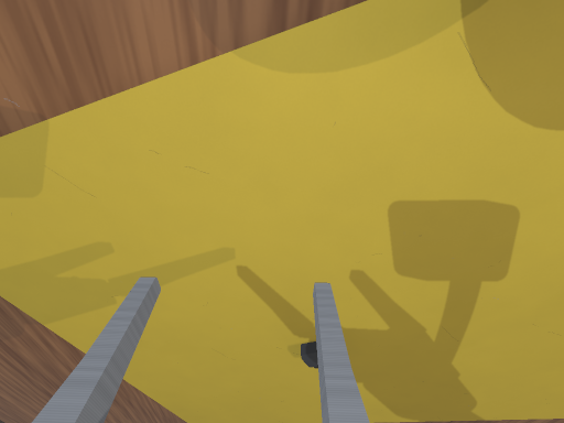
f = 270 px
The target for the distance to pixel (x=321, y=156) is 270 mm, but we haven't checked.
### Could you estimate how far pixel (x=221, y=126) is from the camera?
~109 mm

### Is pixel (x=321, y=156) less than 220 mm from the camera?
yes

